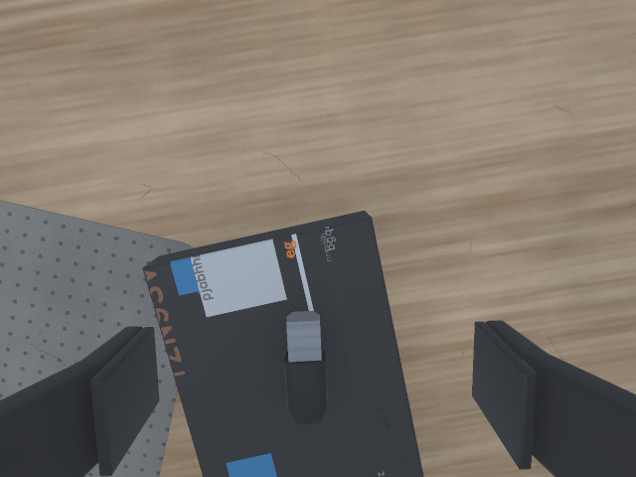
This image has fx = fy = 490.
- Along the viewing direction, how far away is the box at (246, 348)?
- The box at (246, 348) sits about 210mm away.
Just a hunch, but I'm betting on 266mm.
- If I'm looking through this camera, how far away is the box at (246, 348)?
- Its depth is about 210mm.
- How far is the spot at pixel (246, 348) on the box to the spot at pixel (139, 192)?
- About 86mm apart.
